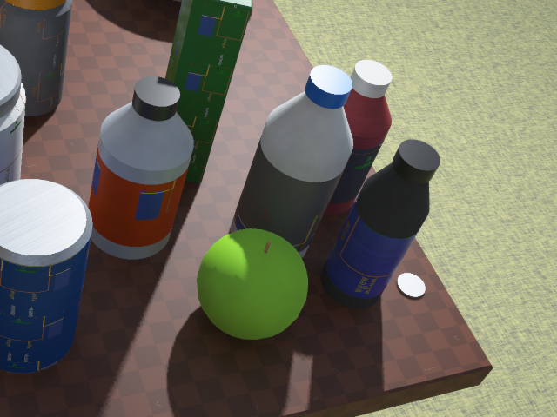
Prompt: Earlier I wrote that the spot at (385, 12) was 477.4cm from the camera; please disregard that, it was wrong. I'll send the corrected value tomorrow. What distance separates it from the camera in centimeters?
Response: 245.8cm

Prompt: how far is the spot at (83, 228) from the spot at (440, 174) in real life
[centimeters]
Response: 162.4cm

